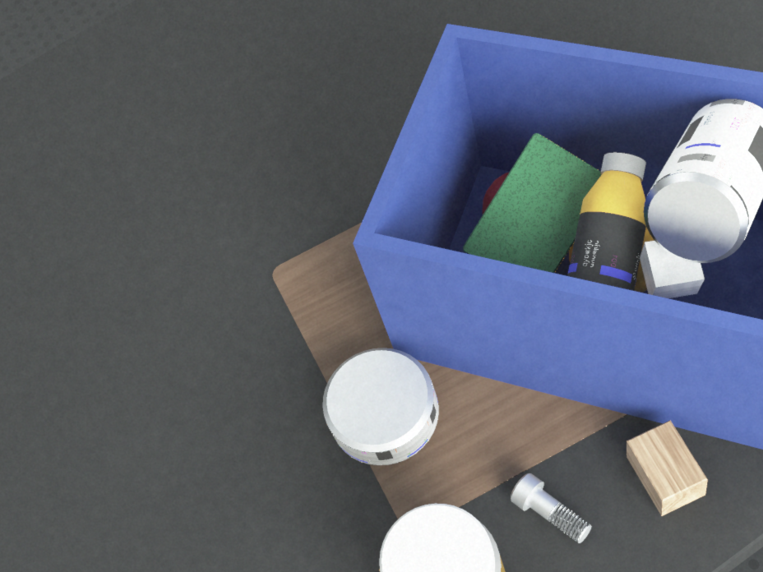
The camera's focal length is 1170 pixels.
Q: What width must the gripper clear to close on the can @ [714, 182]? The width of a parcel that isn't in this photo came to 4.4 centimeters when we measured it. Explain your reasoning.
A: Depth ~ 74.7 cm
Opposite edges: (672, 154), (758, 205)
Span in the image = sqrt((758 - 672)**2 + (205 - 154)**2) = 100 px
True span = depth * span in the image / focal length = 74.7 * 100 / 1170 = 6.4 cm
